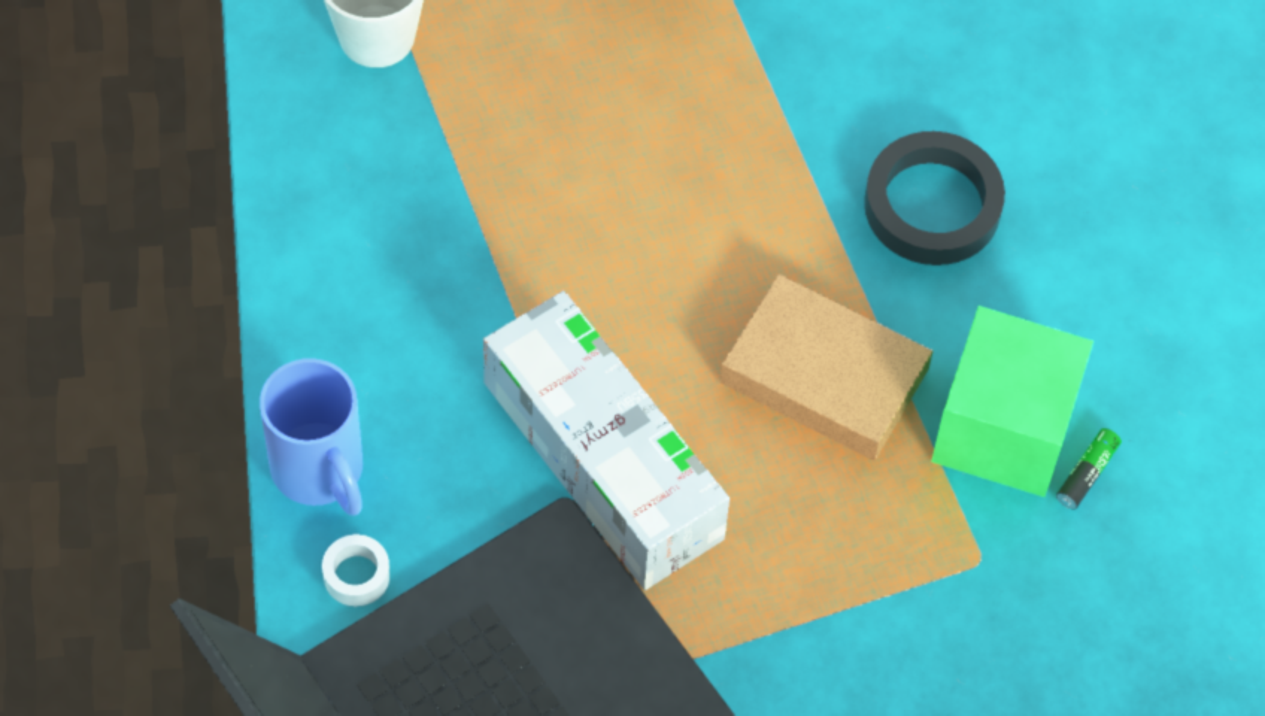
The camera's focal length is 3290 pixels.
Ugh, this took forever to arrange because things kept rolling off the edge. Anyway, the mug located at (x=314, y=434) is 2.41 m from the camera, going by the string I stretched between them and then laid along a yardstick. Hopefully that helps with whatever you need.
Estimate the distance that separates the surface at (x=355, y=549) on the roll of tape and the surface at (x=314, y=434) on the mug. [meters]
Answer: Straight line: 0.1 m.
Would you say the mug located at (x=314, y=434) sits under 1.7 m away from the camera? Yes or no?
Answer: no
